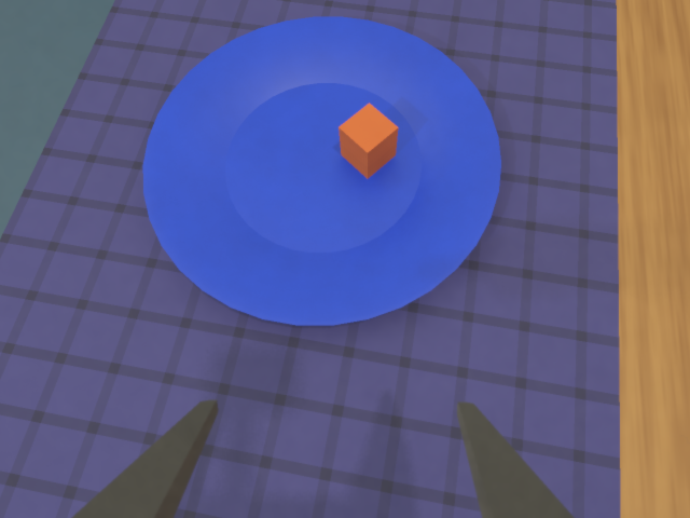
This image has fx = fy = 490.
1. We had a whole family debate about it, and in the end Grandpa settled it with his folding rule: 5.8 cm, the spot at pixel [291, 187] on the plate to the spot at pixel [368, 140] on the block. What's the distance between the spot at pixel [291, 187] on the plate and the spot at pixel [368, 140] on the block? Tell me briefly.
It comes to 5.8 cm.
